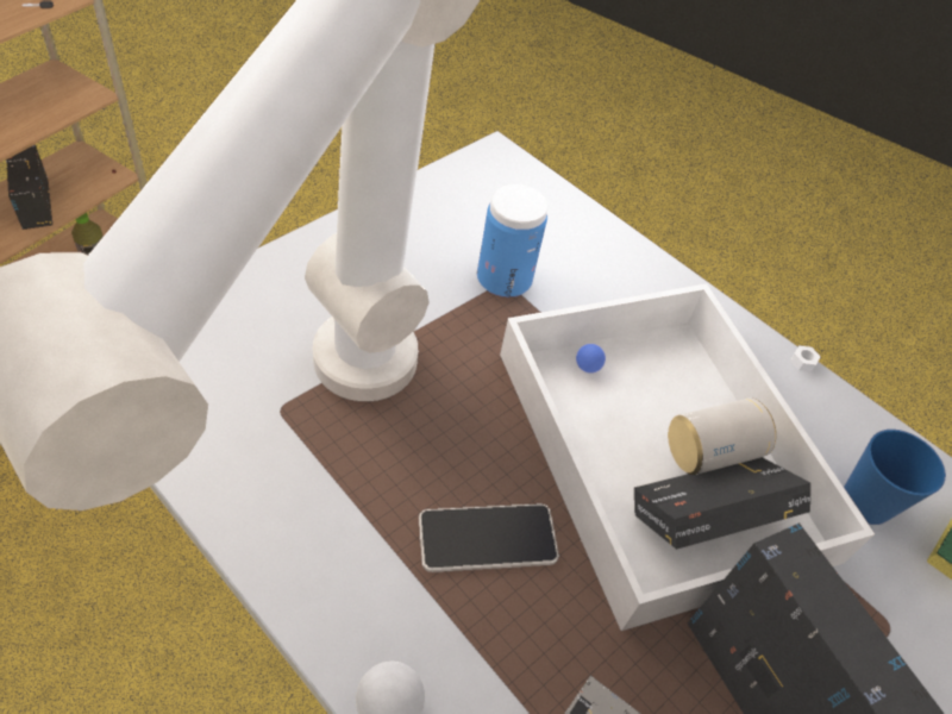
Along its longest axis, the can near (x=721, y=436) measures 12.5 centimetres.
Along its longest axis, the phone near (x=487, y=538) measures 15.6 centimetres.
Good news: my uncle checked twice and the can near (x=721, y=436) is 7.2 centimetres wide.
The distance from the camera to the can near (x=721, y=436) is 96.7 centimetres.
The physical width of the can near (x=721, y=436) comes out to 7.2 centimetres.
